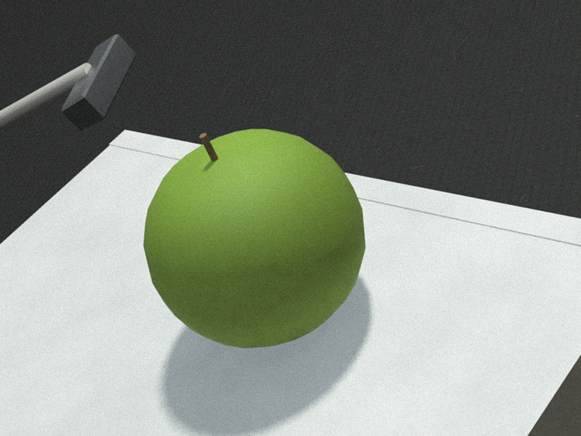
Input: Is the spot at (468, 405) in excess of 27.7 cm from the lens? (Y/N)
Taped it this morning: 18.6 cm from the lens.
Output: N
